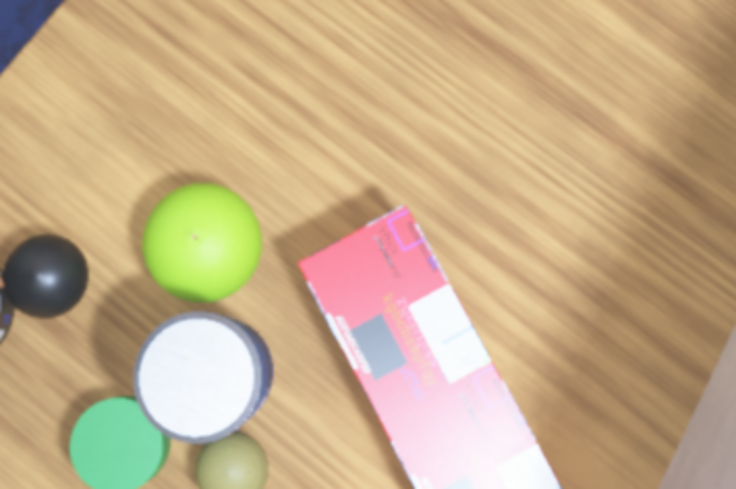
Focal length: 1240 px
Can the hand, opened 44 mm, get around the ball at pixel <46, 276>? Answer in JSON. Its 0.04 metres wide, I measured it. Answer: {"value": true}
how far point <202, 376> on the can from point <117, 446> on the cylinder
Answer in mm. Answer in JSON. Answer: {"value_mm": 92}
